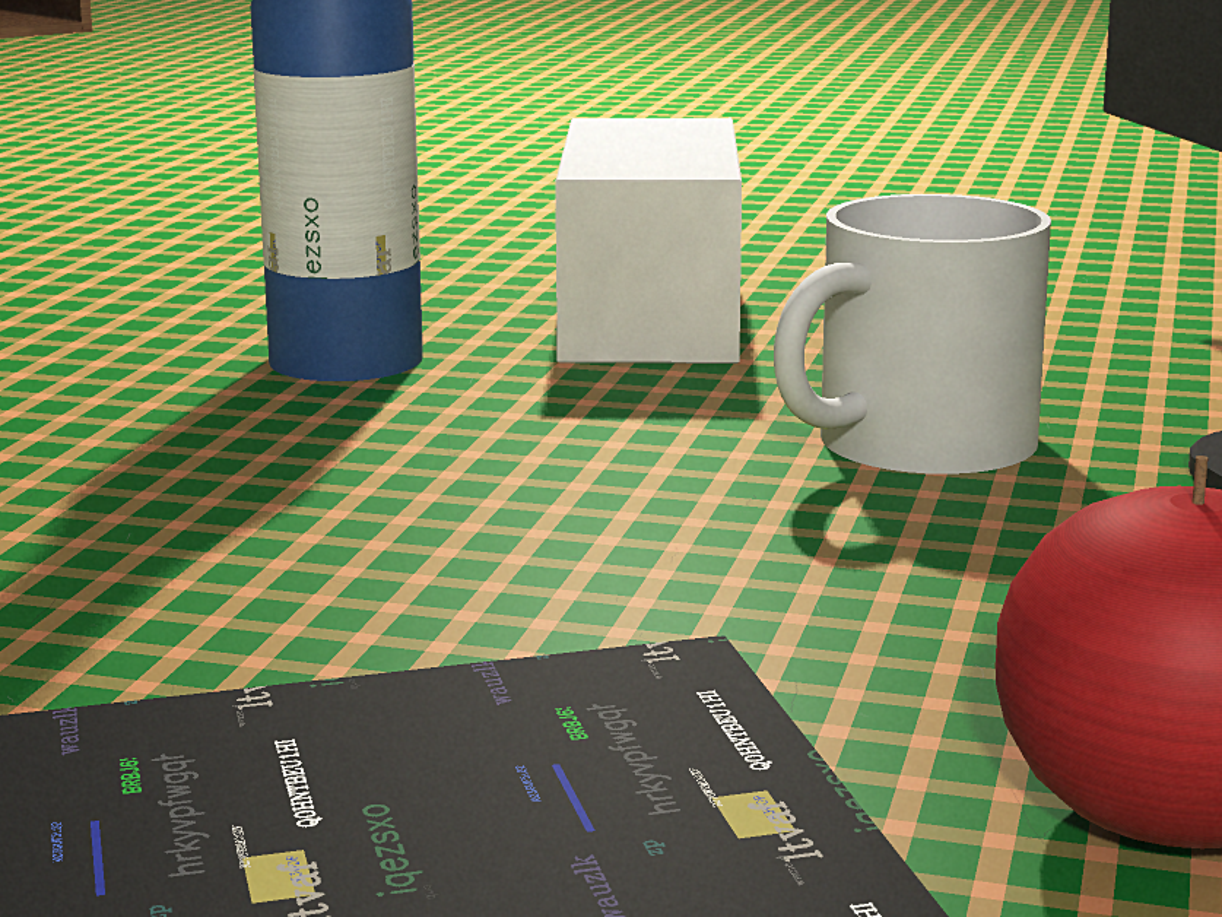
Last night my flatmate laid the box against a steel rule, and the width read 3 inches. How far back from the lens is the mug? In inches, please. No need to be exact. about 30 inches
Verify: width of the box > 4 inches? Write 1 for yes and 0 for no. 0
